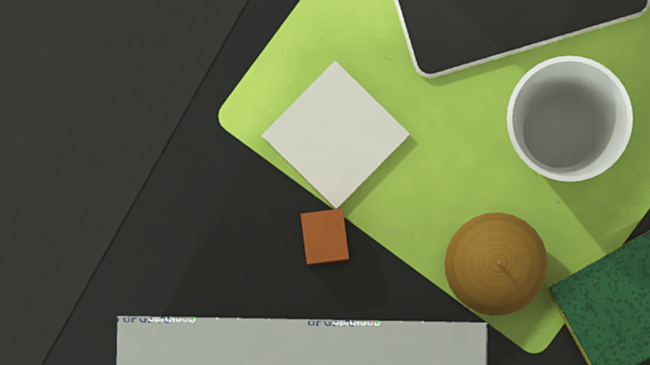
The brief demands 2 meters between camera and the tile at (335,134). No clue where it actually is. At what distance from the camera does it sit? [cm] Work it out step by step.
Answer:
True span ≈ 6.6 cm
Opposite edges: (298, 98), (373, 171)
Span in the image = sqrt((373 - 298)^2 + (171 - 98)^2) = 105 px
Focal length ≈ 3210 px
Distance from the camera = focal length * true span / span in the image = 3210 * 6.6 / 105 = 201.8 cm
